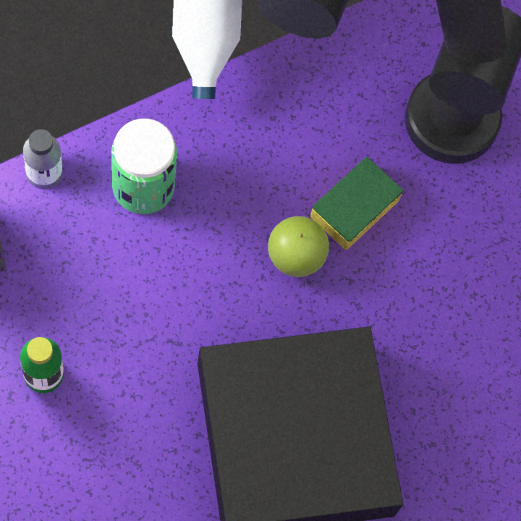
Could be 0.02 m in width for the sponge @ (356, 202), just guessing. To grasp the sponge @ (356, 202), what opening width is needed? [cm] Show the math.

Distance from the camera ≈ 217.9 cm
Endpoints: (337, 183), (375, 223)
Span in pixels = sqrt((375 - 337)^2 + (223 - 183)^2) = 55 px
Focal length ≈ 1680 px
True span = distance from the camera * span in pixels / focal length = 217.9 * 55 / 1680 = 7.1 cm
